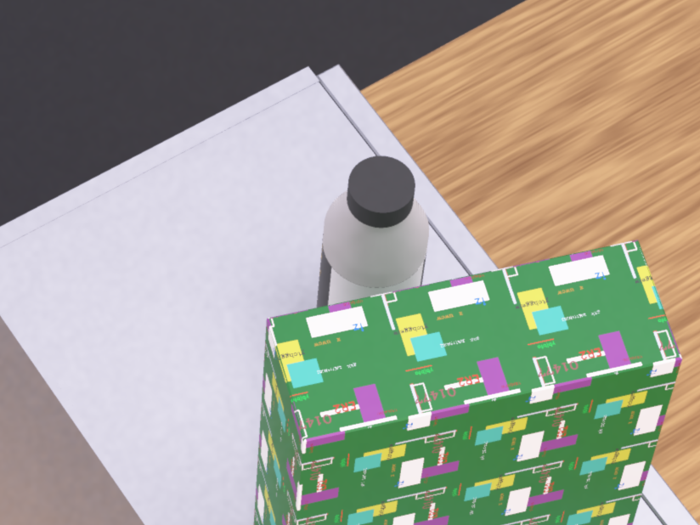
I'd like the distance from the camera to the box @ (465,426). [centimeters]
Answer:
127 cm, roughly.
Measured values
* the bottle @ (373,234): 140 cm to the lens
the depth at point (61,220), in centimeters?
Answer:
That's 152 cm.
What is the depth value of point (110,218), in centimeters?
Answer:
That's 152 cm.
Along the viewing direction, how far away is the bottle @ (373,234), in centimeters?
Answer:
140 cm, going by the figure you gave.
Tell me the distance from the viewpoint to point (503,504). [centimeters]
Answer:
134 cm.
